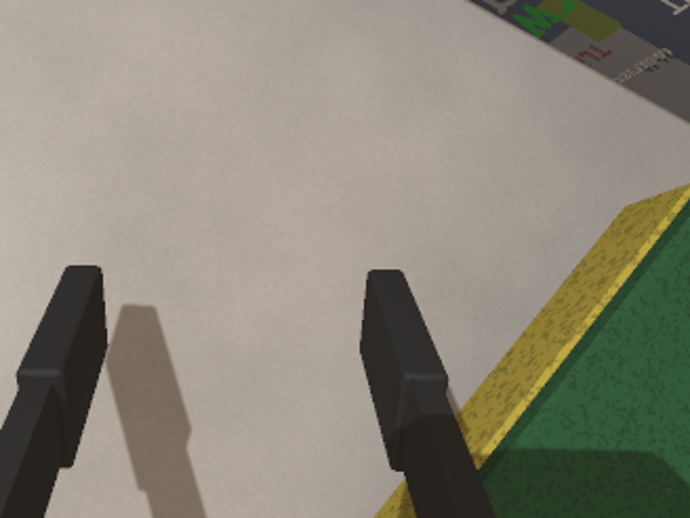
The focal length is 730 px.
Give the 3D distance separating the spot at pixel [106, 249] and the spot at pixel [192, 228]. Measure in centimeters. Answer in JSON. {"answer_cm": 1.6}
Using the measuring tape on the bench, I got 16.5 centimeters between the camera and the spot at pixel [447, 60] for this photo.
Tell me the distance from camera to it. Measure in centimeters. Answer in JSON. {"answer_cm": 16.5}
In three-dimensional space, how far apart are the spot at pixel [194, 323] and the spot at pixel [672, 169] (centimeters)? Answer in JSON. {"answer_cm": 11.5}
